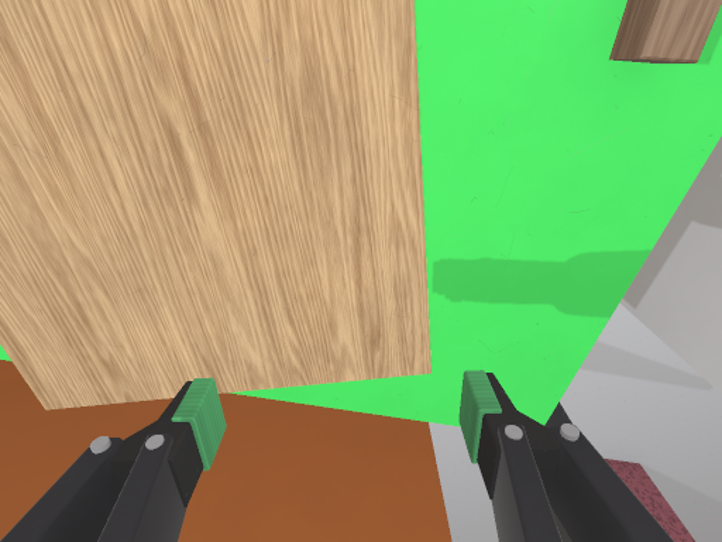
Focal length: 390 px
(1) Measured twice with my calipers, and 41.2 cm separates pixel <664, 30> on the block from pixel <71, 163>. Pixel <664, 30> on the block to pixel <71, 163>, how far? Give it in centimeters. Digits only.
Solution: 41.2
